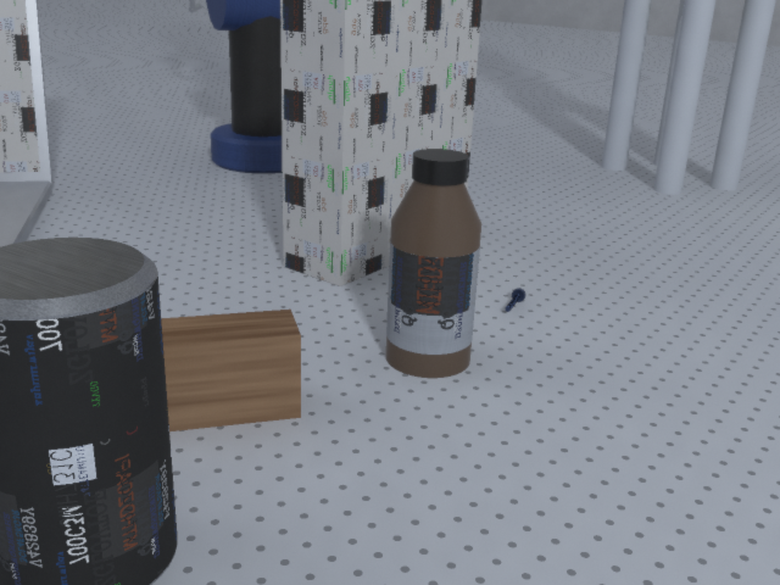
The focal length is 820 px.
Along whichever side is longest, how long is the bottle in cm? About 12.7 centimeters
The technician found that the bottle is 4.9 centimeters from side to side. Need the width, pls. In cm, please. 4.9 centimeters
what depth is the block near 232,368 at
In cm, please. About 40.1 centimeters
